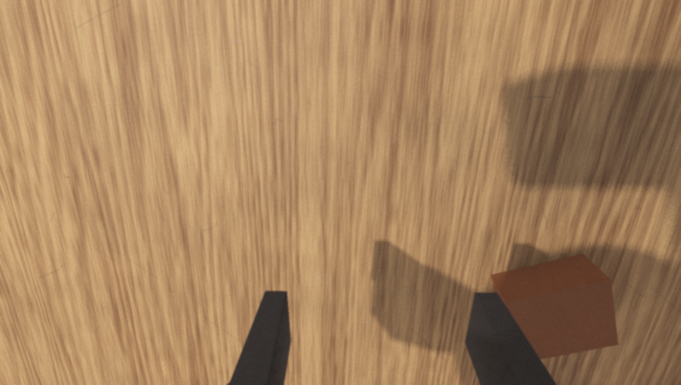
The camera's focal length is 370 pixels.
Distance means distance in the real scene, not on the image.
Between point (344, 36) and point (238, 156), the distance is 63 mm.
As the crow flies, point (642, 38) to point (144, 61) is 180 mm.
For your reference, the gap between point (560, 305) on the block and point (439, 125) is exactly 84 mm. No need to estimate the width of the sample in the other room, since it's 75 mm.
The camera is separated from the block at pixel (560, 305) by 144 mm.
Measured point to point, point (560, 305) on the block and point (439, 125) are 84 mm apart.
